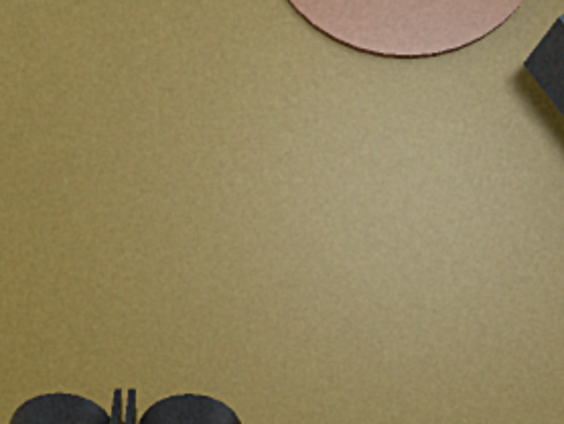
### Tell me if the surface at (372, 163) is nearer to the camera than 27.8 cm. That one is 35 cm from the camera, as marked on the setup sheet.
nope

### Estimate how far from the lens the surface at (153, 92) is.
35.4 cm

